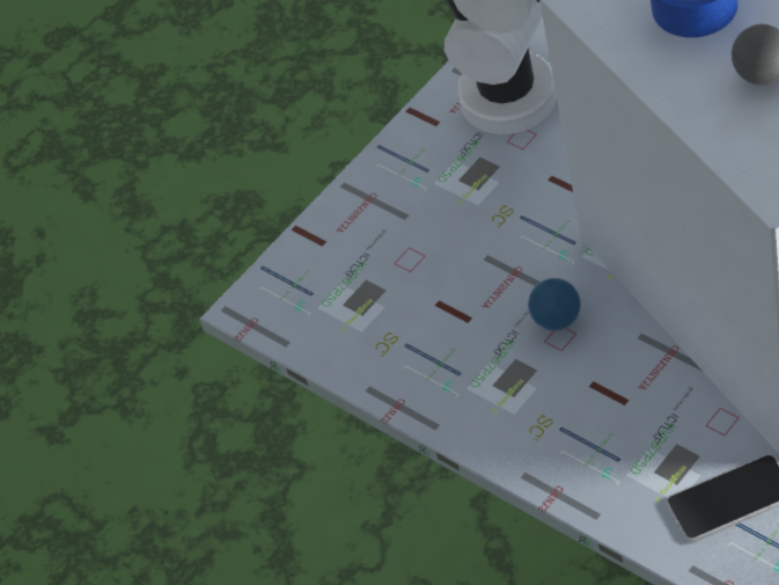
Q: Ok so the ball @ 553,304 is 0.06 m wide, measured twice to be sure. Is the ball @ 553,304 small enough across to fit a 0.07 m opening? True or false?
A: true
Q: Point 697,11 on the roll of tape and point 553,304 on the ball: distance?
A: I get 0.44 m.
